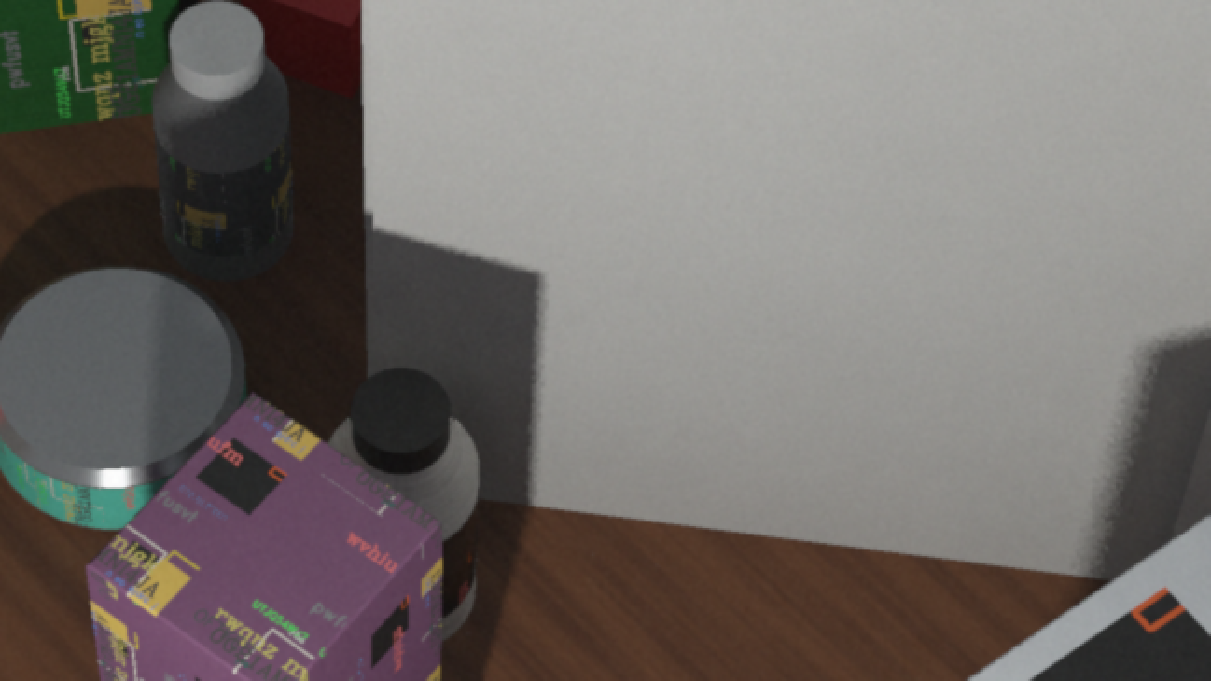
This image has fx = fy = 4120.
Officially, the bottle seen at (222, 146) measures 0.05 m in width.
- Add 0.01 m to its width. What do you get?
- 0.06 m
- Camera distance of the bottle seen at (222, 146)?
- about 1.5 m
